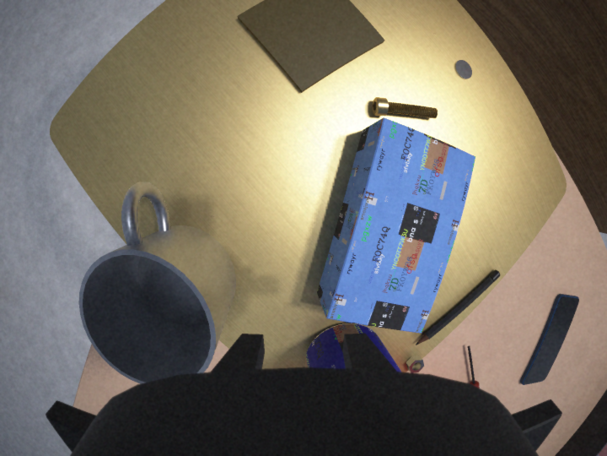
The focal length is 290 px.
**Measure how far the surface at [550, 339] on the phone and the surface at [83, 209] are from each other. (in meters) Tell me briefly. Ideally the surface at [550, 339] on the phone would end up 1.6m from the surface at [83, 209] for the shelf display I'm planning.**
Looks like 1.469m.

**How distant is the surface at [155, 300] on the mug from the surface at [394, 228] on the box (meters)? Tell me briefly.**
About 0.205m.

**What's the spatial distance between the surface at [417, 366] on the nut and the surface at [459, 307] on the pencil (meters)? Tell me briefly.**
About 0.074m apart.

